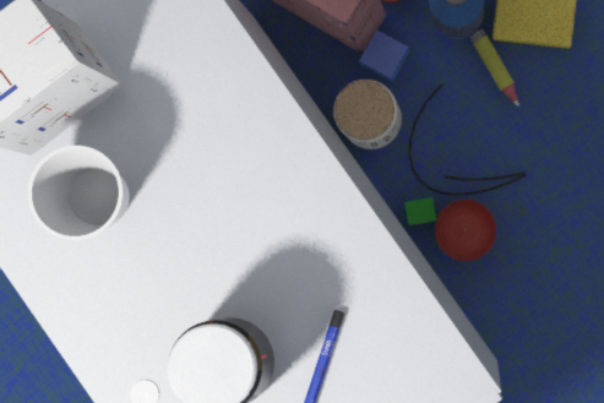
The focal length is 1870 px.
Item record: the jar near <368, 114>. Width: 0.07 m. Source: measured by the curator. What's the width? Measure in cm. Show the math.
Physical size: about 7.0 cm, as given
No estimate is needed, so the answer is 7.0 cm.
